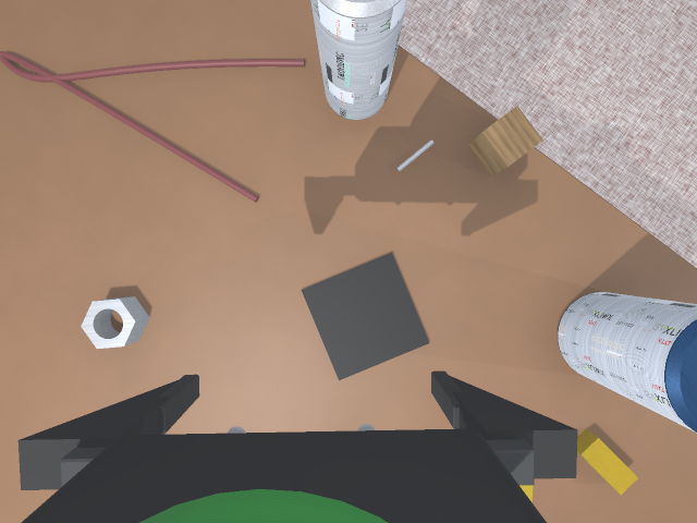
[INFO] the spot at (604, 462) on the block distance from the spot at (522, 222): 21cm
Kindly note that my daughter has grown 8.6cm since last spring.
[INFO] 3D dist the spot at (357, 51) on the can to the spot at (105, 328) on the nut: 29cm
